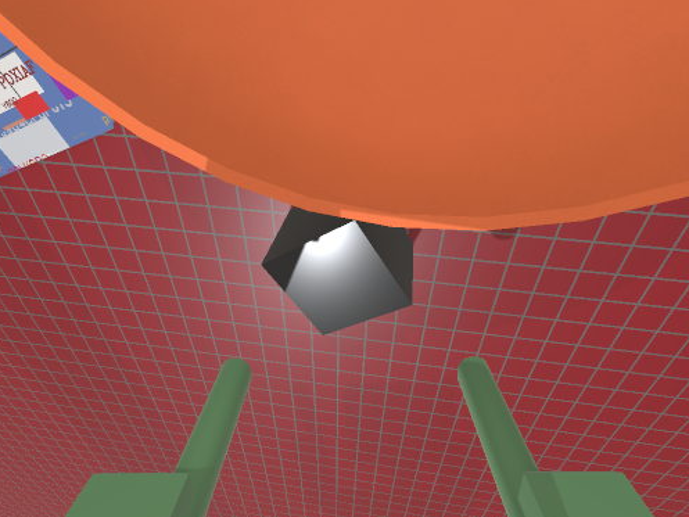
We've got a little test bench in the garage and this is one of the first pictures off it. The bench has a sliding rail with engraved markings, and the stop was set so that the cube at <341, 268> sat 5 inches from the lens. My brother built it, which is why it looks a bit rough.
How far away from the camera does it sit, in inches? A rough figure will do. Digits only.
5
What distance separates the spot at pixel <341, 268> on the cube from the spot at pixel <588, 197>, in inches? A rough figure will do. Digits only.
3
